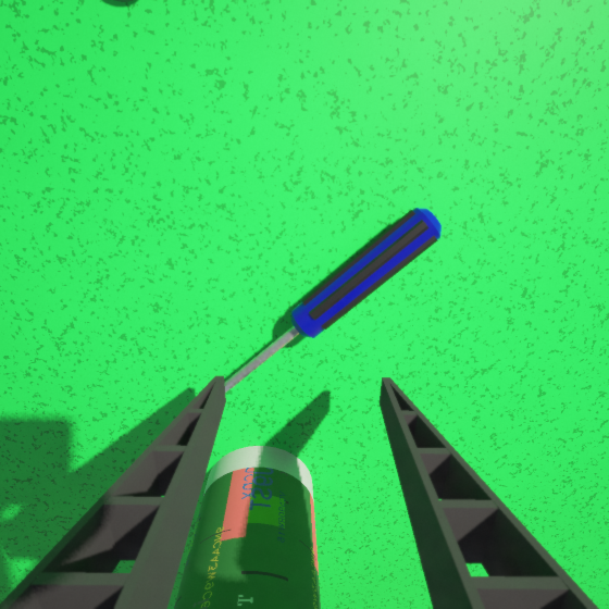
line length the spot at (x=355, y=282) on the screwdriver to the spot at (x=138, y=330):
10.4 cm.
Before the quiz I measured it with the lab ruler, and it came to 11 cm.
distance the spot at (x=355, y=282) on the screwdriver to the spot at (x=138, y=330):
11 cm.
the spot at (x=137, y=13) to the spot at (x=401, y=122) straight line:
10.8 cm.
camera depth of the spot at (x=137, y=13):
13.3 cm.
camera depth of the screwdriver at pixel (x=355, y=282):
15.6 cm.
